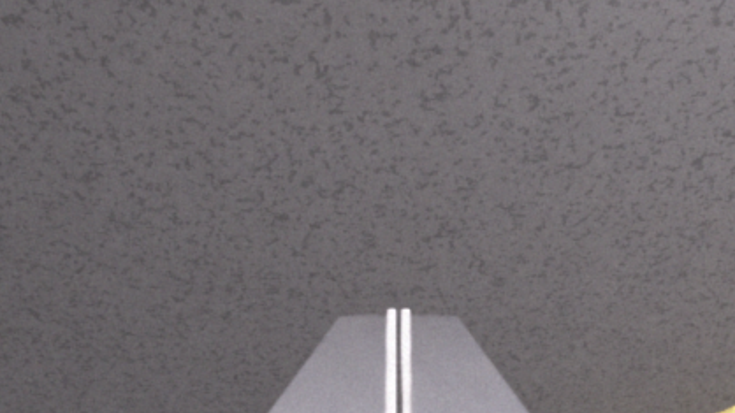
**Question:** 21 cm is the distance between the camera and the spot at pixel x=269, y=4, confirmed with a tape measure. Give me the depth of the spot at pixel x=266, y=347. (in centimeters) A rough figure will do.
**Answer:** 37 cm.

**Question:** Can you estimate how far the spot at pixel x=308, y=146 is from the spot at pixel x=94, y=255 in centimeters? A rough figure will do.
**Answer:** 13 cm.

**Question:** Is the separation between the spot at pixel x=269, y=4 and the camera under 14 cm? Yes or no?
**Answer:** No.

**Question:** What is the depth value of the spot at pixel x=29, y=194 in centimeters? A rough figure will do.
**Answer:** 27 cm.

